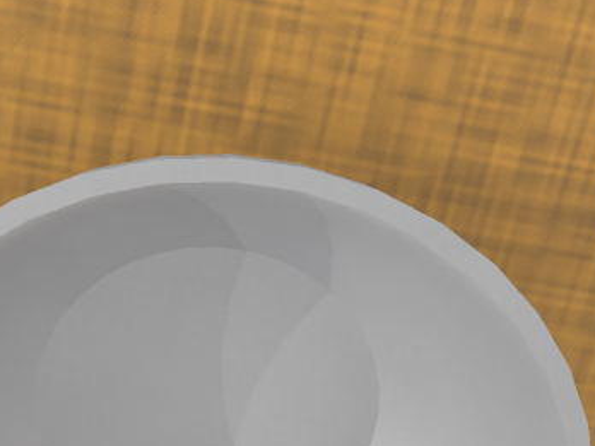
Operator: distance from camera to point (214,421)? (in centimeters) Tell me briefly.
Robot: Approximately 18.9 cm.
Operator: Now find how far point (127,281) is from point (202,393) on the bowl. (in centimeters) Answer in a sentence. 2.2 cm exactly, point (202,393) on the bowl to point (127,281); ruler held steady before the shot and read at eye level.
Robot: It comes to 2.2 cm.
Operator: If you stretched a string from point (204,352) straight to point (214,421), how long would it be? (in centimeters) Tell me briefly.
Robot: Straight line: 1.2 cm.
